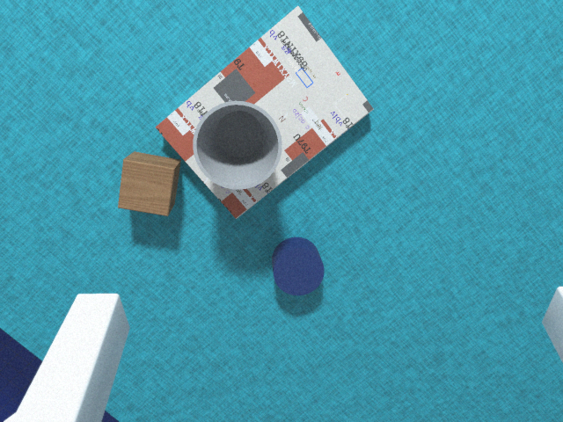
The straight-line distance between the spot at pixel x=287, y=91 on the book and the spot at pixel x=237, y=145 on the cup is 2.7 in.
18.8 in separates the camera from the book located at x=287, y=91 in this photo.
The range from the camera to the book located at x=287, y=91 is 18.8 in.
